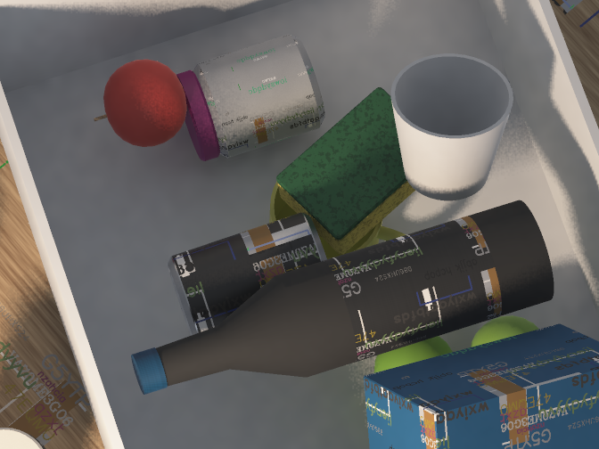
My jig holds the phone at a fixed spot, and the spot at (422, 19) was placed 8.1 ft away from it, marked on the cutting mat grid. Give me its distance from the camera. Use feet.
8.1 ft.
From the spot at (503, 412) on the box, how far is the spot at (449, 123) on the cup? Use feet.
0.9 ft.
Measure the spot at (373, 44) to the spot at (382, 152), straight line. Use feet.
0.6 ft.
